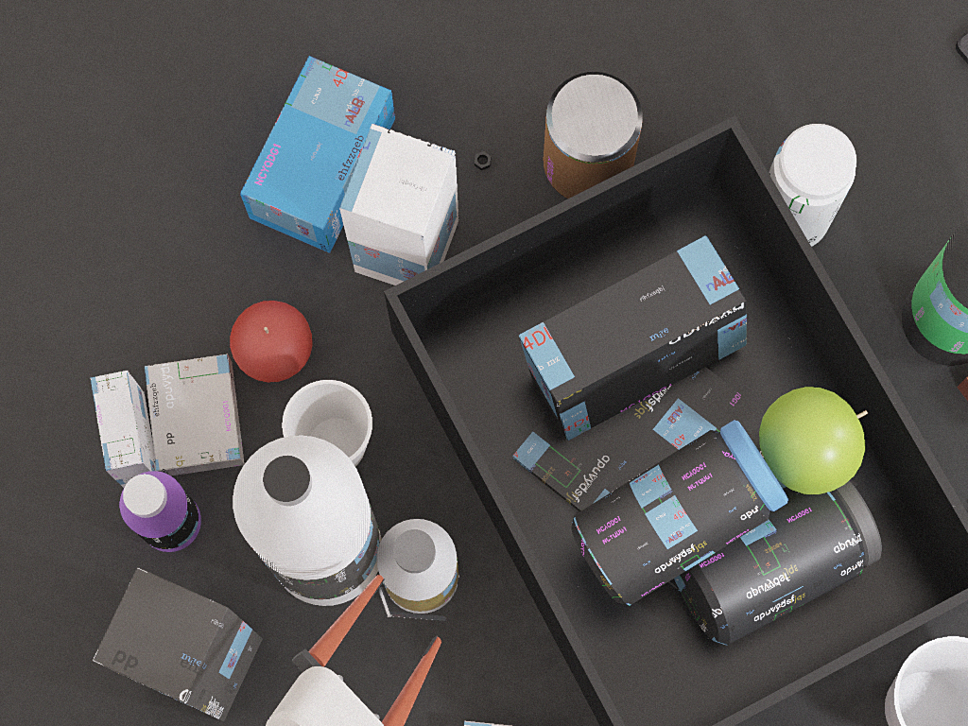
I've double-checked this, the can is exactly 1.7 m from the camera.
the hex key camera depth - 1.51 m
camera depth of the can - 1.7 m
